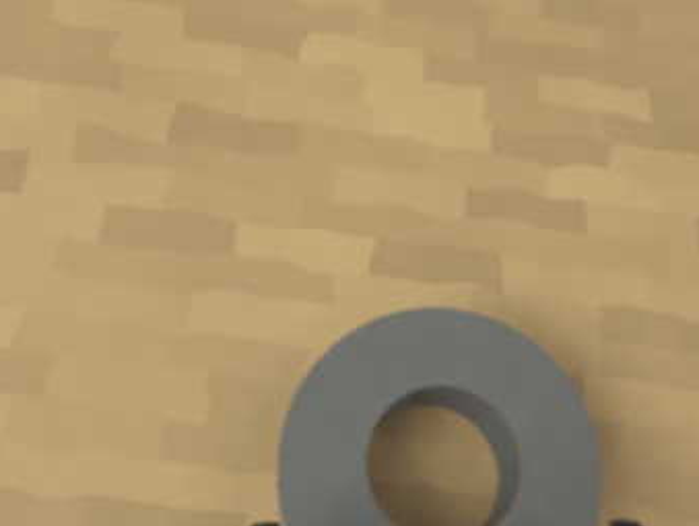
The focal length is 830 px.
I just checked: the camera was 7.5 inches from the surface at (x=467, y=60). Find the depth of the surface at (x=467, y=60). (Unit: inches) 7.5
